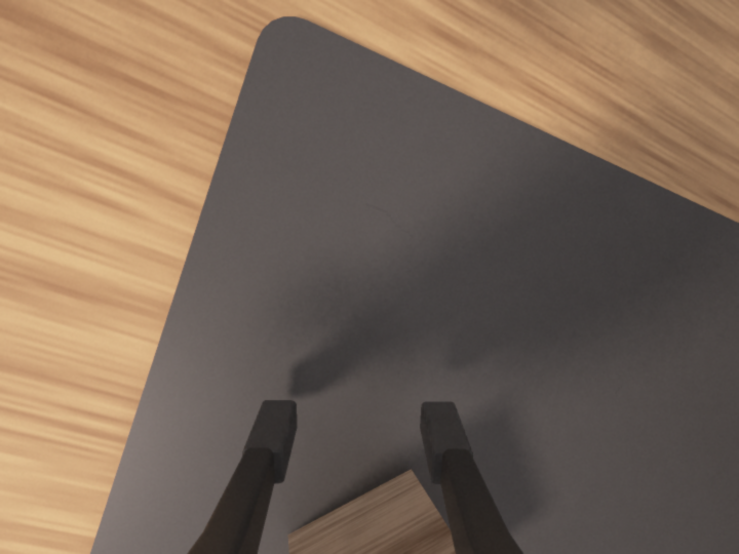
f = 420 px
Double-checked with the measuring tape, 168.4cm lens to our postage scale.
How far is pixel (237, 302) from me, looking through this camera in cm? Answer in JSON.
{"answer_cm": 11.8}
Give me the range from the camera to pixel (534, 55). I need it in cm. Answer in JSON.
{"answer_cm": 13.6}
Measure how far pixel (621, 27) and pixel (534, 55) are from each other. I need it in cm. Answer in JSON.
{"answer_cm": 3.6}
